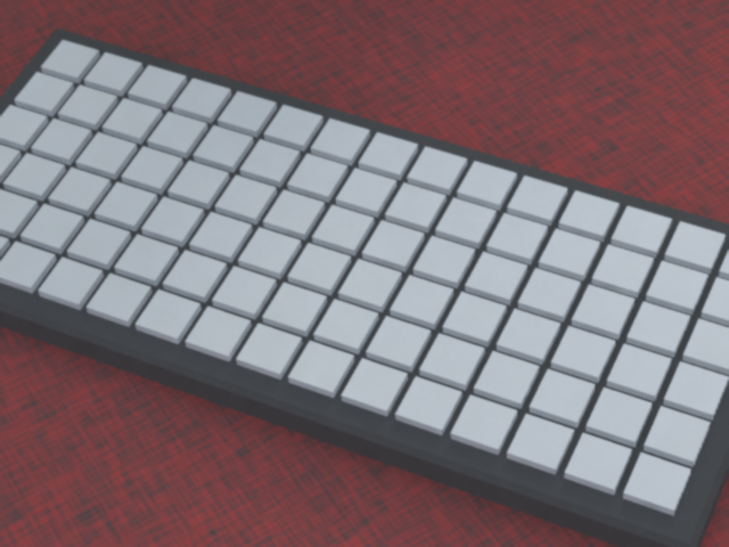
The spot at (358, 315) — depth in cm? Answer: Approx. 59.4cm
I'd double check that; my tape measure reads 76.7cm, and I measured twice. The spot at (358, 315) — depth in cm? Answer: 76.7cm
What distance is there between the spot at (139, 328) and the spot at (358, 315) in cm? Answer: Approx. 9.4cm
